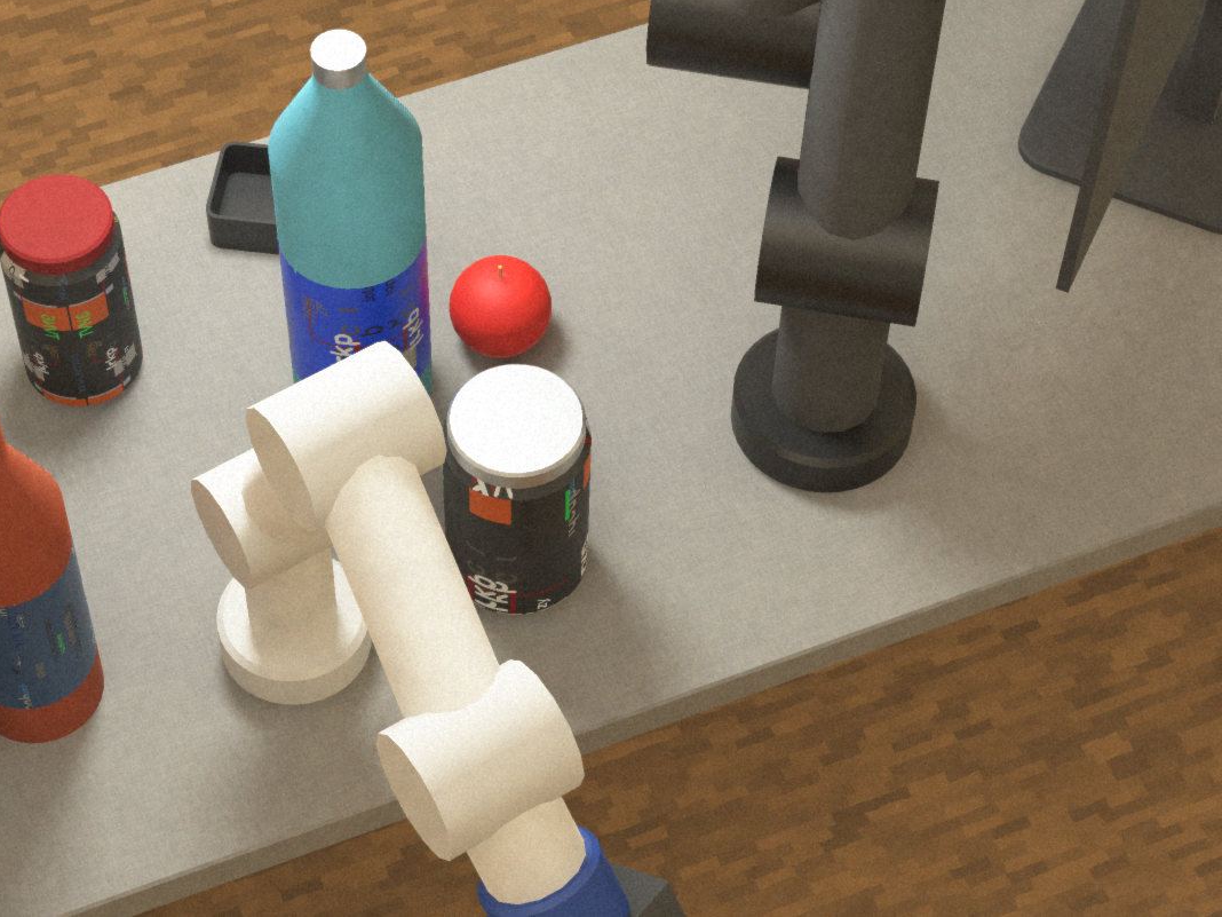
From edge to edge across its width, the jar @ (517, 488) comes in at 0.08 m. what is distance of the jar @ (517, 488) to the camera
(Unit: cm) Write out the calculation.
Physical size = 8.0 cm (as stated)
Edge pixels: (443, 489), (588, 489)
Apparent size = 588 − 443 = 145 px
Focal length ≈ 2880 px
Depth = focal length × physical size ÷ apparent size = 2880 × 8.0 ÷ 145 = 158.9 cm
